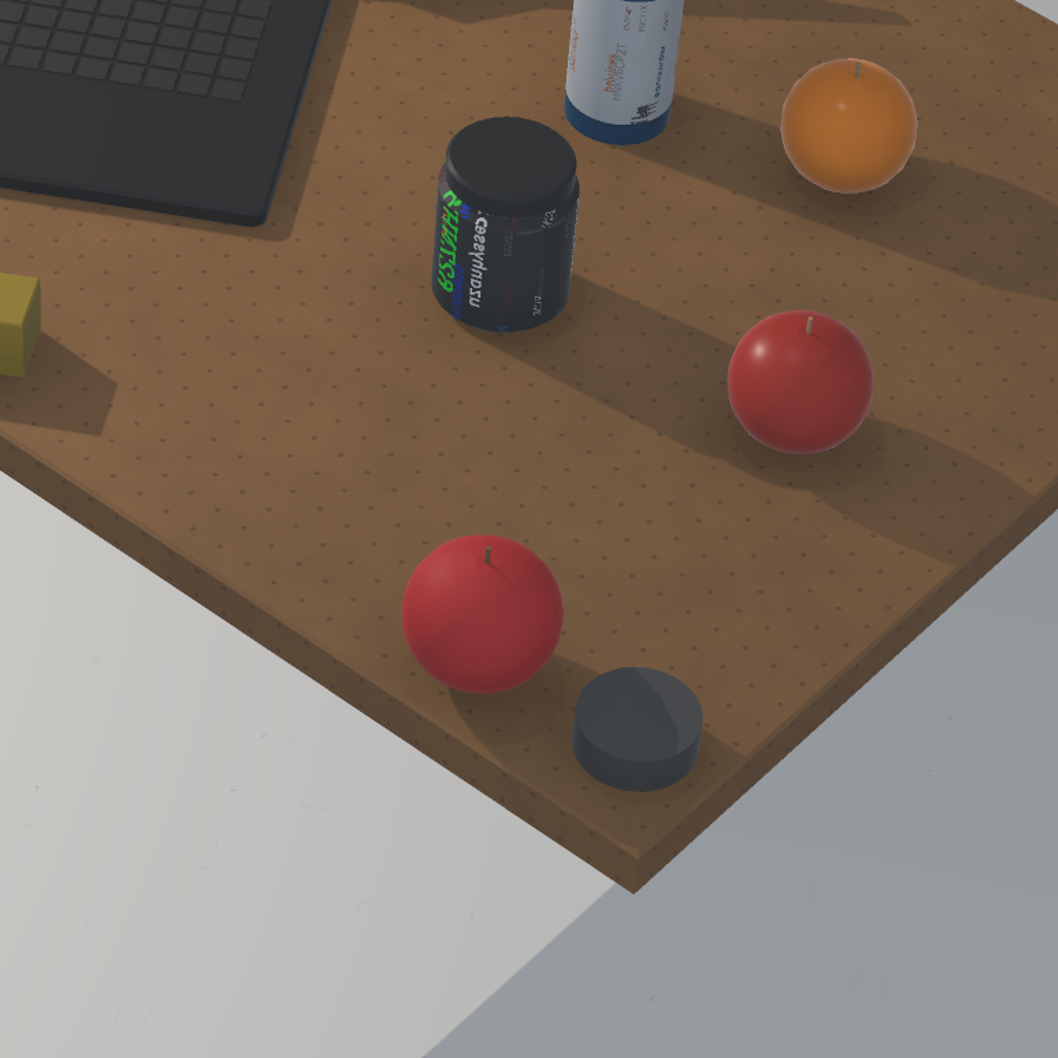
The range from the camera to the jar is 2.22 m.
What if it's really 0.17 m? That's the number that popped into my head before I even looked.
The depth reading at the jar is 2.22 m.
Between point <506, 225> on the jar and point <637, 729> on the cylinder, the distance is 0.31 m.
